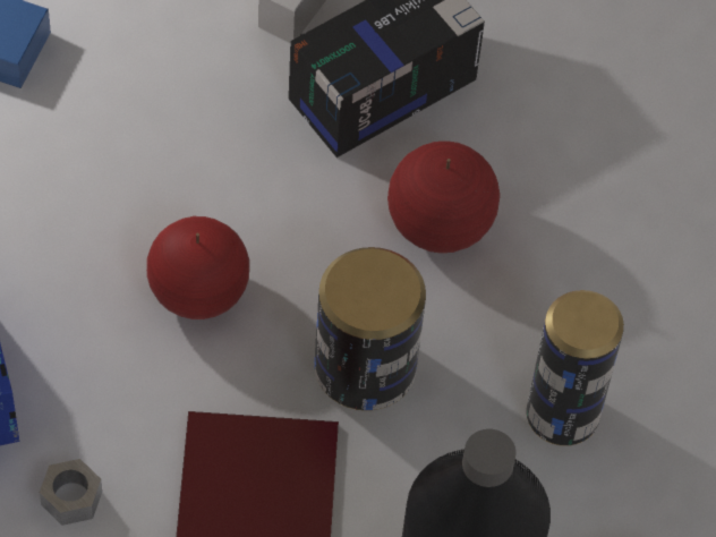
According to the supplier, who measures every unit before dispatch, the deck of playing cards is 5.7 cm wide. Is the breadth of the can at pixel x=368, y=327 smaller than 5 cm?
no
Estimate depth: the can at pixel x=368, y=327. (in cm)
179
